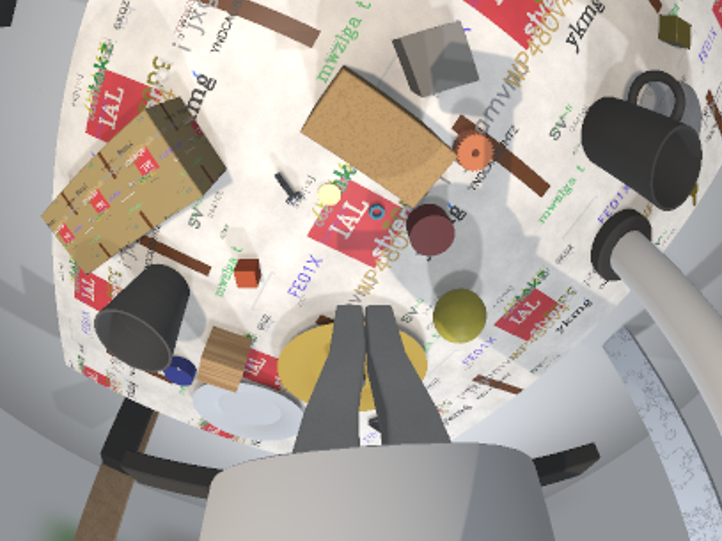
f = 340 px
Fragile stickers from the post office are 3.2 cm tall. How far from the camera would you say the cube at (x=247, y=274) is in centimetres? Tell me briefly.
Relative to the camera, the cube at (x=247, y=274) sits at a depth of 31 cm.
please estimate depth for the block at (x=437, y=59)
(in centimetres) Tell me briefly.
The depth of the block at (x=437, y=59) is 19 cm.
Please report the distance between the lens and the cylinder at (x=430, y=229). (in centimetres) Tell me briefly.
The camera sees the cylinder at (x=430, y=229) at a depth of 29 cm.
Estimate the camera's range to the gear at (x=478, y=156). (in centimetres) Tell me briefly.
Relative to the camera, the gear at (x=478, y=156) sits at a depth of 26 cm.
